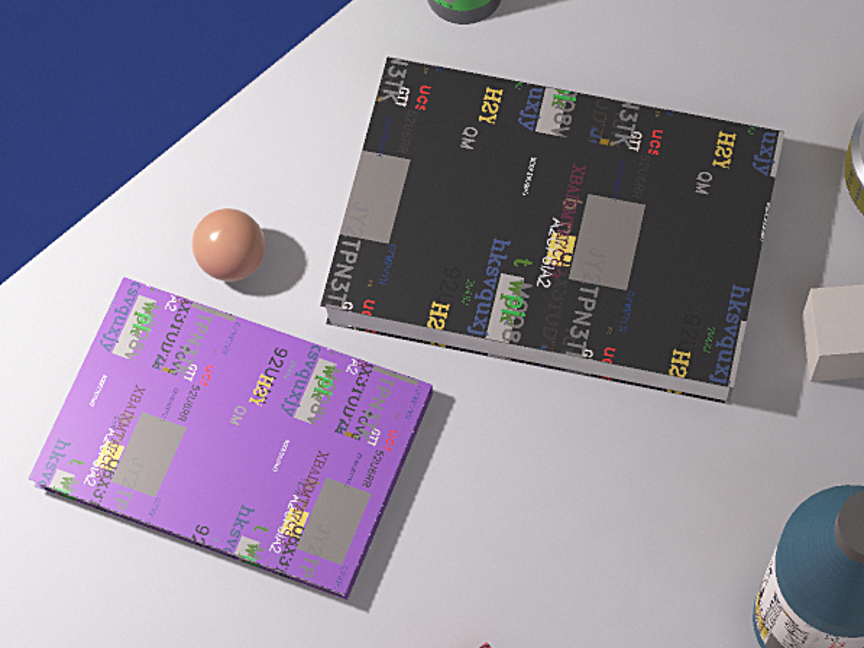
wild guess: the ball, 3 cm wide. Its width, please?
Around 4 cm
